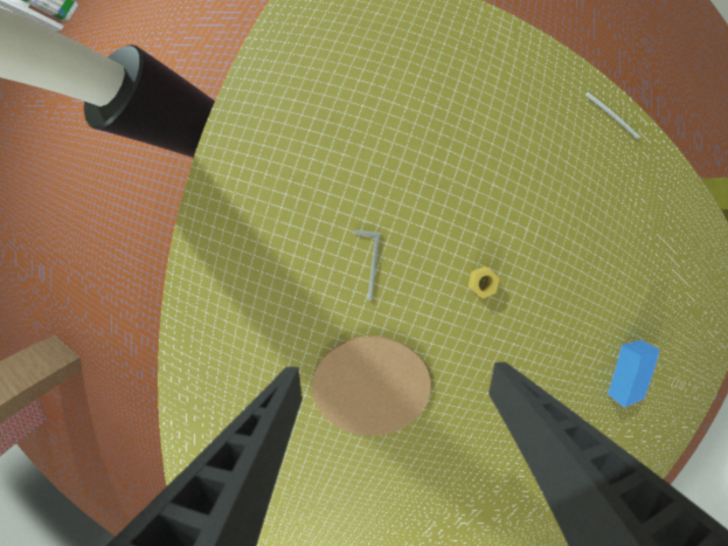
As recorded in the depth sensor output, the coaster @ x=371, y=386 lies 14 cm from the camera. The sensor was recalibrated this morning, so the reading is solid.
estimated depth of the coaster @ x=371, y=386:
14 cm.
